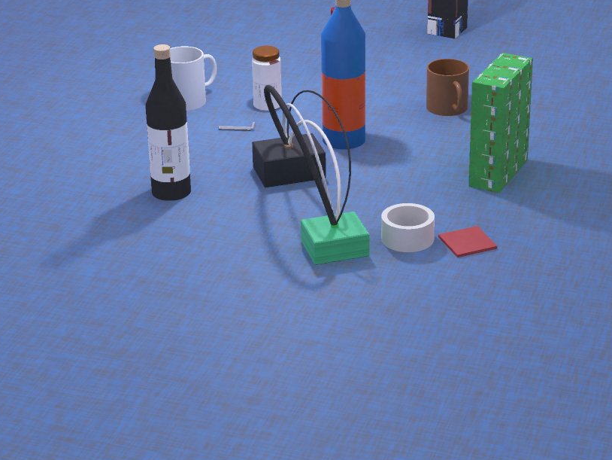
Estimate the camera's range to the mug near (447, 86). About 3.46 m.
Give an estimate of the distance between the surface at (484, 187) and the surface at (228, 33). About 0.95 m.
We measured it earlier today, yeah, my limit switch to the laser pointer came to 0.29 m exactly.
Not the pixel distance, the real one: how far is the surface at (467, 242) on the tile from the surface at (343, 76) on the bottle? About 0.47 m.
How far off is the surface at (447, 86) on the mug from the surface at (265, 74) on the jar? About 0.38 m.
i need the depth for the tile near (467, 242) About 3.02 m.
